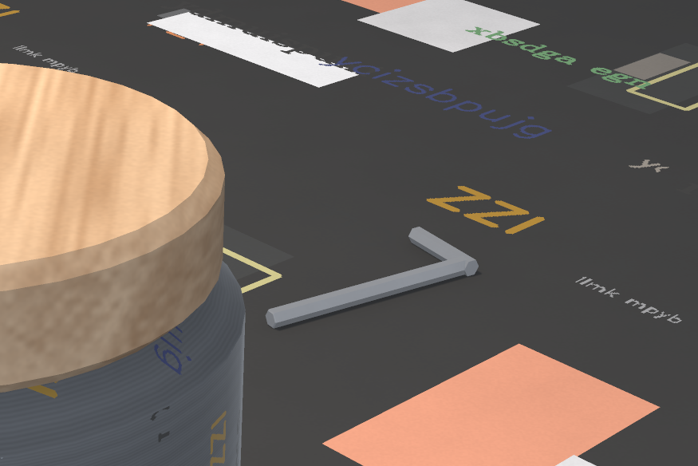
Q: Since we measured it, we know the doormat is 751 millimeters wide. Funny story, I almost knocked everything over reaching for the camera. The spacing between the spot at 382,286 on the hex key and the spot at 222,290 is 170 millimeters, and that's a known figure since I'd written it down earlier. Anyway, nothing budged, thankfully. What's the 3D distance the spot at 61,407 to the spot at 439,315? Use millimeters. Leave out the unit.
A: 192
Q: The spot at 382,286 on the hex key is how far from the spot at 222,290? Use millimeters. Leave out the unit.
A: 170
